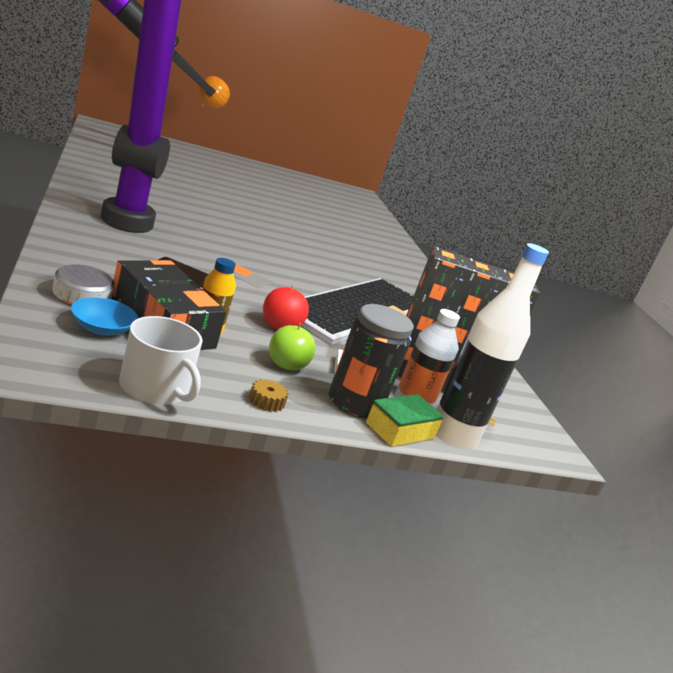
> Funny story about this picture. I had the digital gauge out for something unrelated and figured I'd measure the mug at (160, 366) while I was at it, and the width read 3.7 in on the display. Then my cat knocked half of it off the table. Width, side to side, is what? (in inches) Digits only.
3.7
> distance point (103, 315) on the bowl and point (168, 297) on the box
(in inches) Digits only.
4
